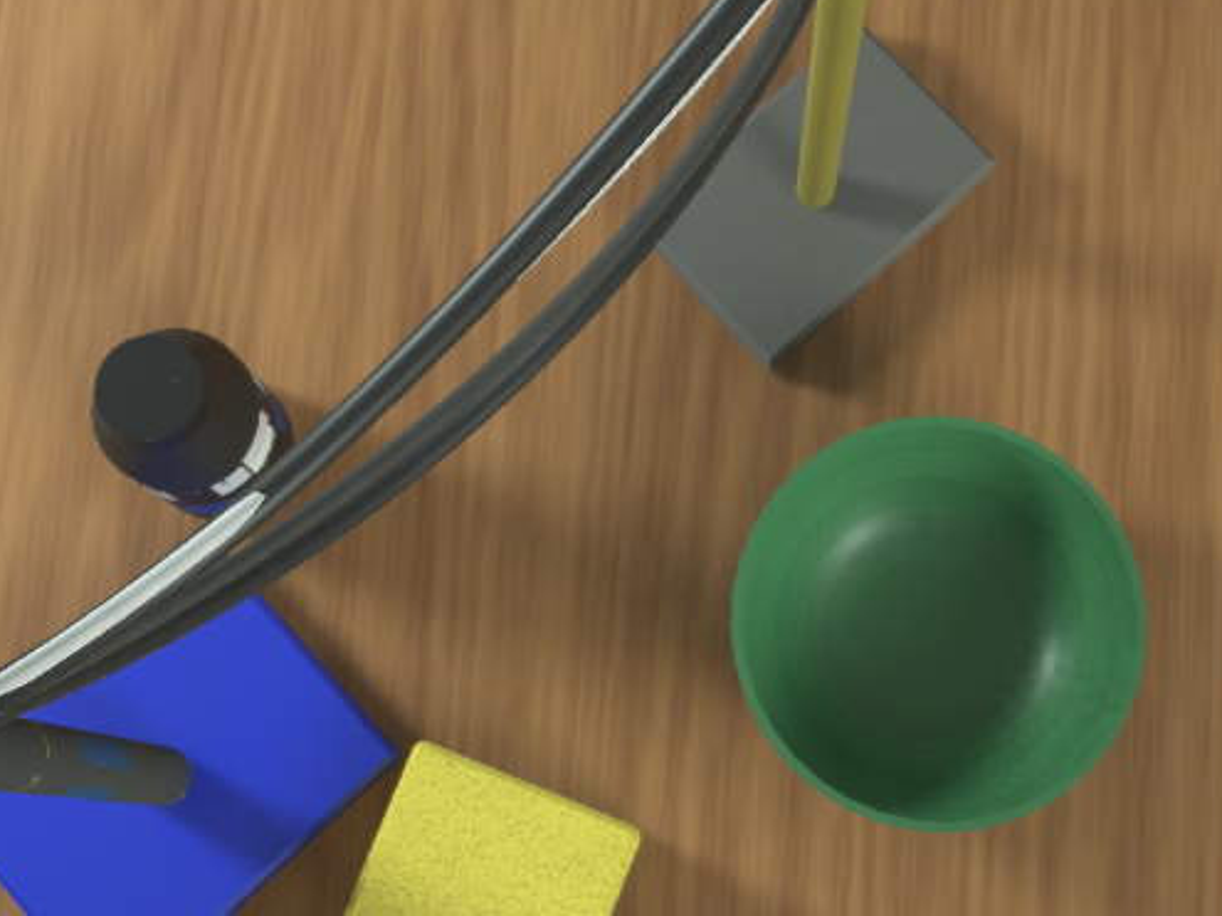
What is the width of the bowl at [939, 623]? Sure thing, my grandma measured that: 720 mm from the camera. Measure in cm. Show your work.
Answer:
Distance from the camera ≈ 72.0 cm (as stated)
Opposite edges: (790, 475), (1087, 772)
Size in pixels = √((1087 − 790)² + (772 − 475)²) = 420 px
Focal length ≈ 2490 px
Physical size = distance from the camera × size in pixels / focal length = 72.0 × 420 / 2490 = 12.1 cm
